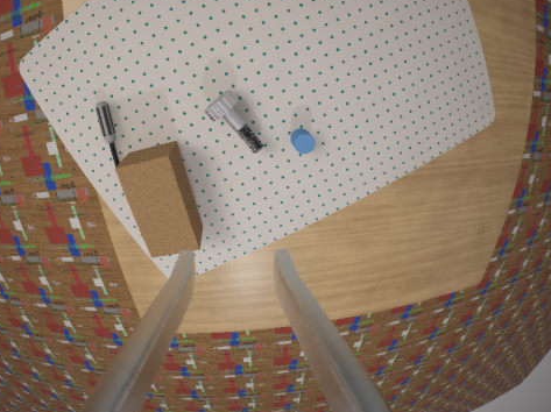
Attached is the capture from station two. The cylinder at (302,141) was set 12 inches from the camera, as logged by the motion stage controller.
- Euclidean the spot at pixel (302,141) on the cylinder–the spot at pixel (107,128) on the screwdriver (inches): 7.9
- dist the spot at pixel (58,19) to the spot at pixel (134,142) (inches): 27.9
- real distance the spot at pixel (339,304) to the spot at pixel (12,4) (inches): 45.8
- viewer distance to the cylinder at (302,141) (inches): 12
